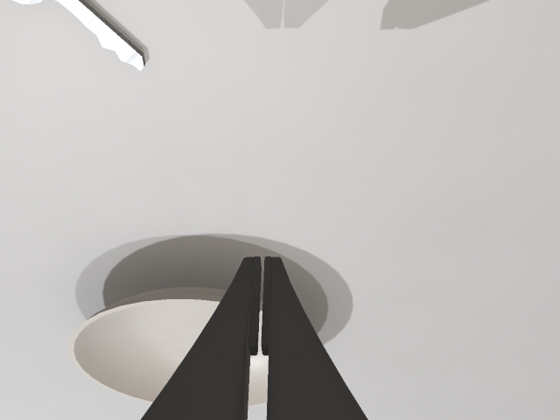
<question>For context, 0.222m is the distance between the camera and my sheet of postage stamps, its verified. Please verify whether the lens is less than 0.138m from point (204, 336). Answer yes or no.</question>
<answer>Yes</answer>
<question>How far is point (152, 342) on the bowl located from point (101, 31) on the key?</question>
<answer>0.215m</answer>
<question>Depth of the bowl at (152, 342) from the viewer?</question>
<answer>0.302m</answer>
